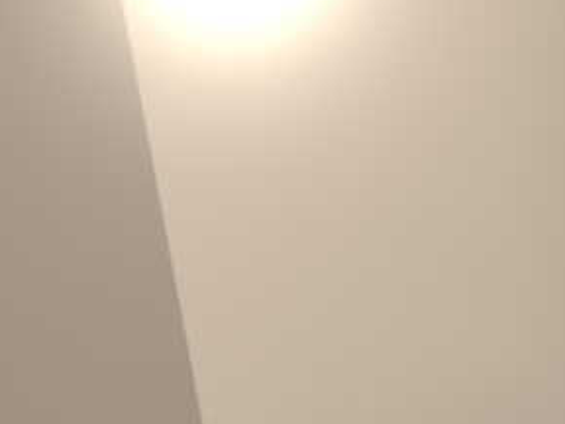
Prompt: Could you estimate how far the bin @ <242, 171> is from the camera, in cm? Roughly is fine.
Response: The bin @ <242, 171> is at a depth of 27cm.

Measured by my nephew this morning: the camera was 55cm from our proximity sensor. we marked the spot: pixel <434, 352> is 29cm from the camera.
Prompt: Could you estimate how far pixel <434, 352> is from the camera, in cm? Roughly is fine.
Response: The camera depth at pixel <434, 352> is 29cm.

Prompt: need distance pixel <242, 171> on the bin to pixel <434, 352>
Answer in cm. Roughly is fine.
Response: The segment joining pixel <242, 171> on the bin and pixel <434, 352> has a length of 7cm.

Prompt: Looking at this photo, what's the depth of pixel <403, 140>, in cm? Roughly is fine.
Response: The camera depth at pixel <403, 140> is 27cm.

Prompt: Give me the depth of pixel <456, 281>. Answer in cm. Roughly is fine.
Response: The z-distance from the camera to pixel <456, 281> is 28cm.

